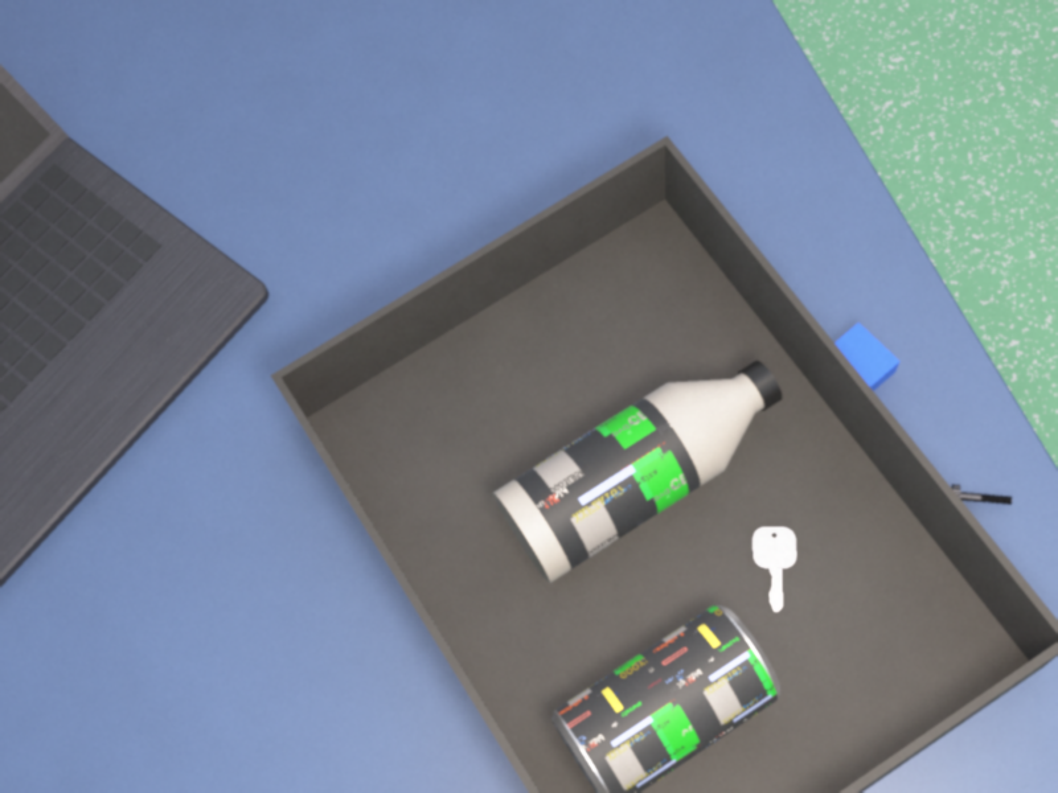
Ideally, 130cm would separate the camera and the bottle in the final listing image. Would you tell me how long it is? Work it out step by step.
Depth ≈ 89.8 cm
Edge pixels: (519, 539), (773, 377)
Span in the image = √((773 − 519)² + (539 − 377)²) = 301 px
Focal length ≈ 1470 px
Actual span = depth × span in the image ÷ focal length = 89.8 × 301 ÷ 1470 = 18.4 cm
